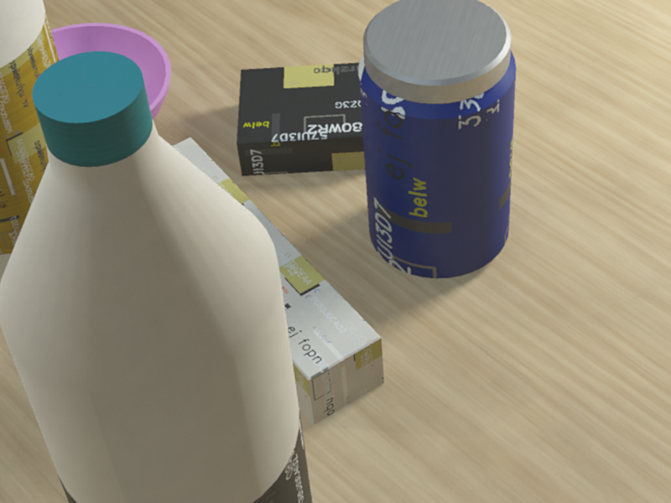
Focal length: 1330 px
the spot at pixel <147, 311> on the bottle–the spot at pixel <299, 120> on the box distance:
40.7 cm
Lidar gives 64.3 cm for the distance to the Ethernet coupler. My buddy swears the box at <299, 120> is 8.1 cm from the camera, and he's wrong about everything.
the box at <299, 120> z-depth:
77.2 cm
